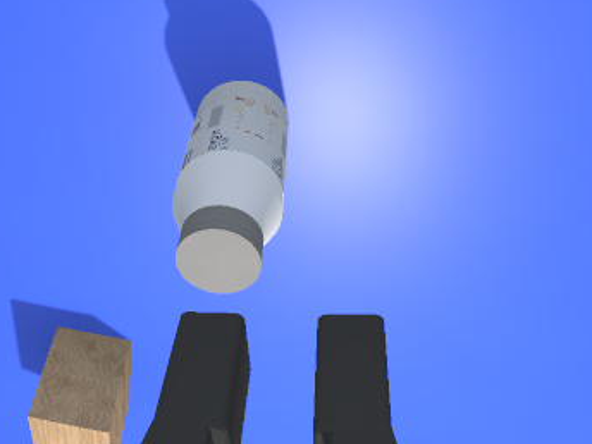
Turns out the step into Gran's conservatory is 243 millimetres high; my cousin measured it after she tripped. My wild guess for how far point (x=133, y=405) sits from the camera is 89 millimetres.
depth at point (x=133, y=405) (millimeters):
448
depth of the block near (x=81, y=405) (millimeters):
362
